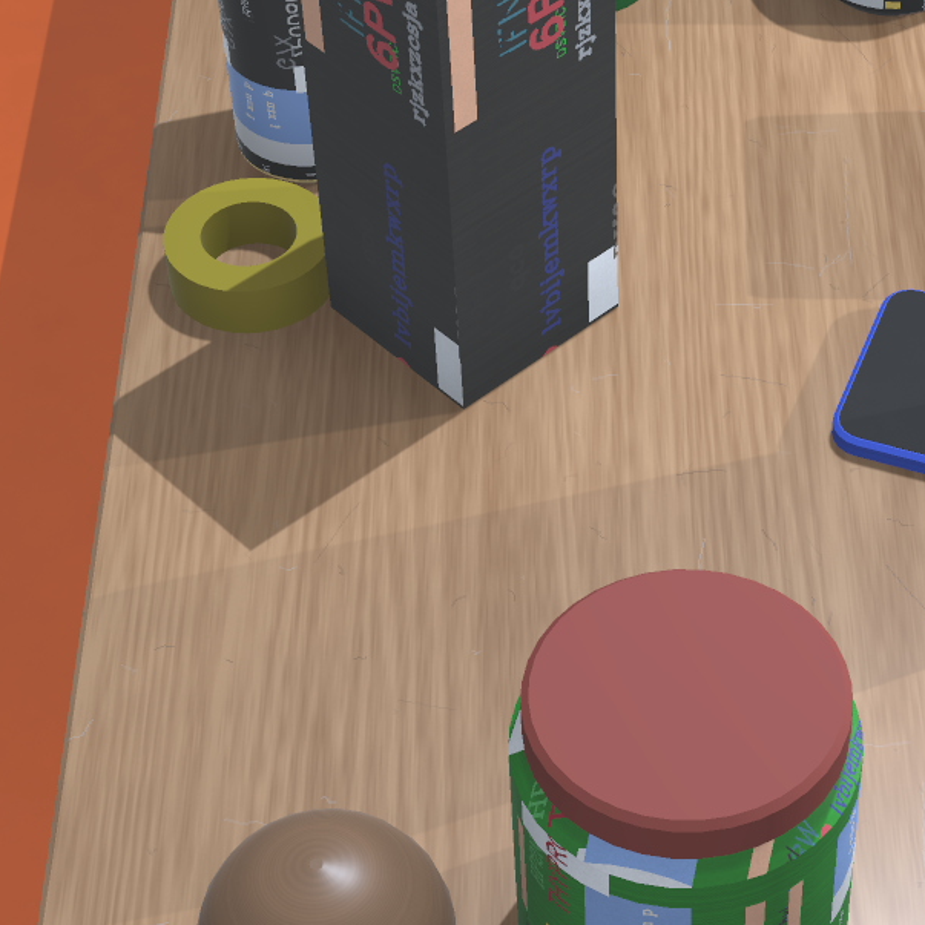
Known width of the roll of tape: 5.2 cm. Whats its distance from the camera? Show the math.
Real size = 5.2 cm (given)
Opposite edges: (168, 264), (322, 247)
Size in the image = √((322 − 168)² + (264 − 247)²) = 155 px
Focal length ≈ 2770 px
Depth = focal length × real size / size in the image = 2770 × 5.2 / 155 = 92.9 cm
